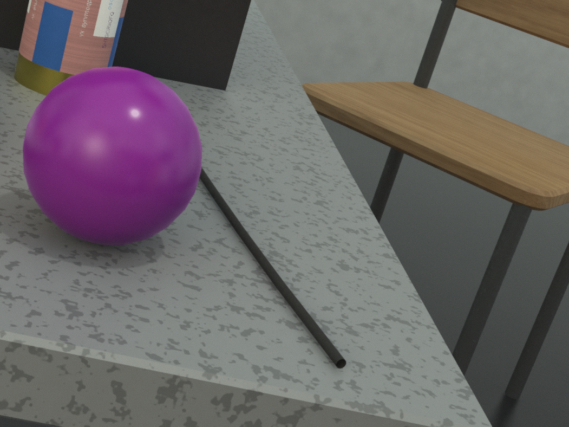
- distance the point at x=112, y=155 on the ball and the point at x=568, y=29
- 1.501 meters
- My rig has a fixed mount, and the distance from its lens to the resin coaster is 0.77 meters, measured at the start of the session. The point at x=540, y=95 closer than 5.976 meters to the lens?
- yes
